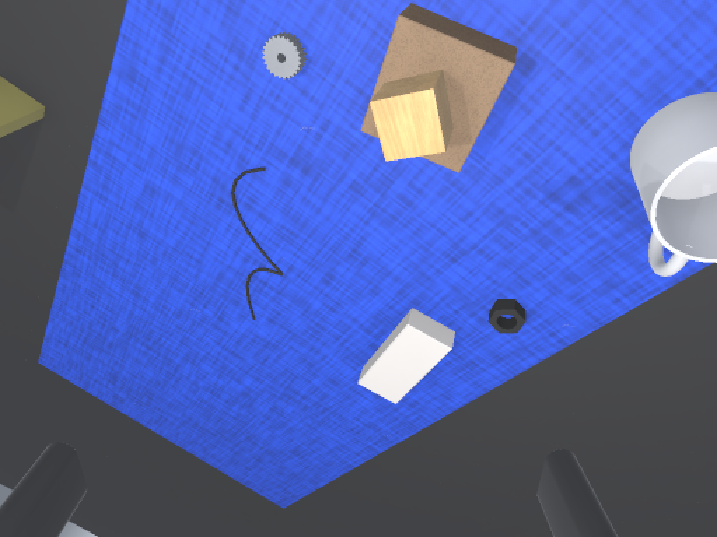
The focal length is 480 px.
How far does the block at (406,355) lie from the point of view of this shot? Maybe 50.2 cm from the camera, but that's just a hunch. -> 54.4 cm
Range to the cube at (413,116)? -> 31.5 cm
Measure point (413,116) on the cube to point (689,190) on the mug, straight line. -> 23.6 cm
